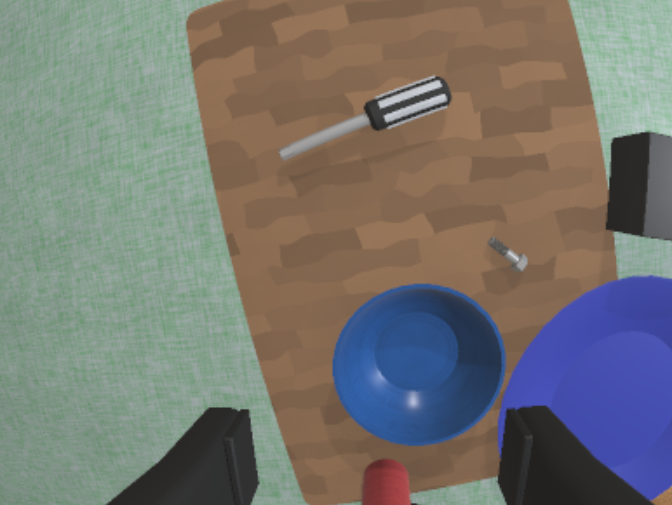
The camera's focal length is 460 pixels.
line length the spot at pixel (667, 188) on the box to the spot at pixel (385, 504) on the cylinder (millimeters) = 310
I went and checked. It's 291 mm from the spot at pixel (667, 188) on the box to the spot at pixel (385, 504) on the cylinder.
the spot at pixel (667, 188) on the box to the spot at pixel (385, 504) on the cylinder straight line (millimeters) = 291
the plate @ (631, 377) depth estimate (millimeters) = 308
